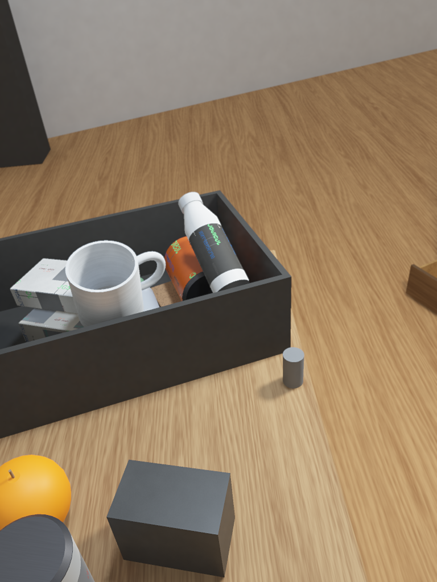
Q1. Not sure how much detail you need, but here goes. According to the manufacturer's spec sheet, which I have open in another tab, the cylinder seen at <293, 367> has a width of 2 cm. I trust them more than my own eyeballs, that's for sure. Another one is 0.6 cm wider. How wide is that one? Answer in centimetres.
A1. 2.6 cm

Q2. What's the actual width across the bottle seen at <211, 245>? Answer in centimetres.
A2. about 3.7 cm

